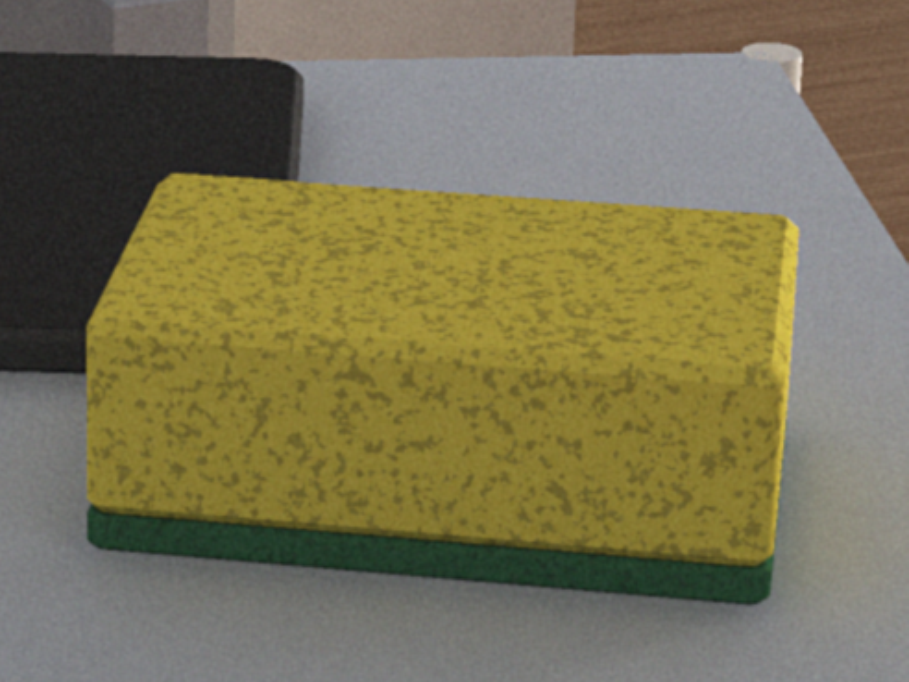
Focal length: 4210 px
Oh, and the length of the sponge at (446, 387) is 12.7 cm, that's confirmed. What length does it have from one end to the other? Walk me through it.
Physical size ≈ 12.7 cm (given)
No estimate is needed, so the answer is 12.7 cm.
